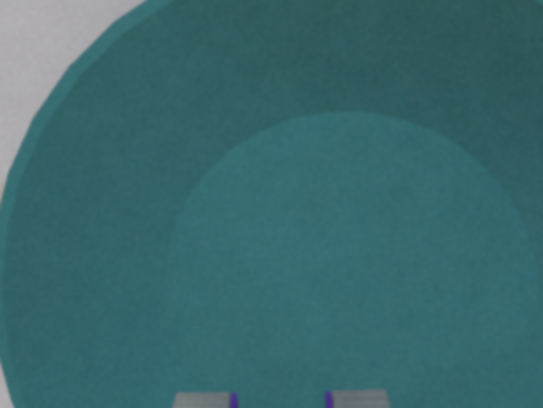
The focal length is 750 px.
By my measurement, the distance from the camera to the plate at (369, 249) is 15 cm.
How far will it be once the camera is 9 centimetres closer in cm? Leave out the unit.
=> 6
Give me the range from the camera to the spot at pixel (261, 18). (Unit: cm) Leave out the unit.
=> 13.2
